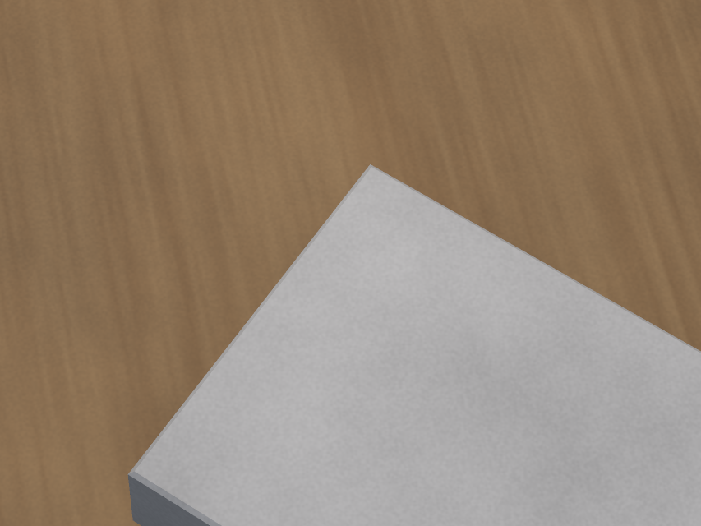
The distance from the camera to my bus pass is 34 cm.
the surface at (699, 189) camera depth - 45.1 cm
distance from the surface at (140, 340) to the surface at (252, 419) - 3.9 cm
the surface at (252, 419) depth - 39.9 cm
